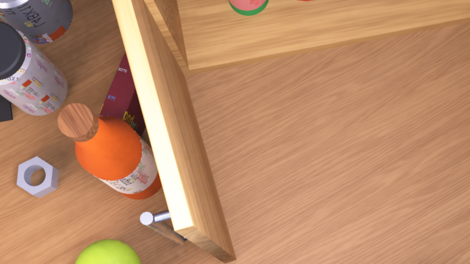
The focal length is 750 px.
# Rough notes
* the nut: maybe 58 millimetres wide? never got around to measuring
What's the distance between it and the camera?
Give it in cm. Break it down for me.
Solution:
Actual size ≈ 4.9 cm
Edge pixels: (19, 165), (56, 189)
Size in pixels = √((56 − 19)² + (189 − 165)²) = 44 px
Distance from the camera = focal length × actual size / size in pixels = 750 × 4.9 / 44 = 83.5 cm
